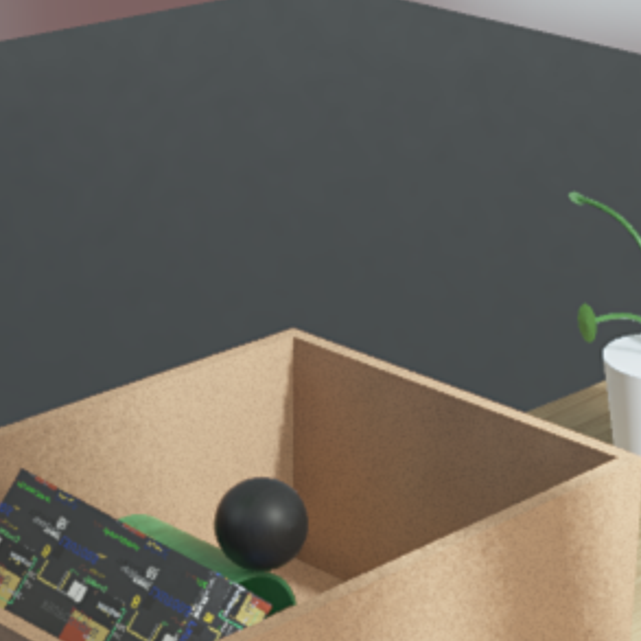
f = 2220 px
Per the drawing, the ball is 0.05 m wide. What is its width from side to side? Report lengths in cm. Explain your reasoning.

Actual size = 5.0 cm (from the question)
No estimate is needed, so the answer is 5.0 cm.
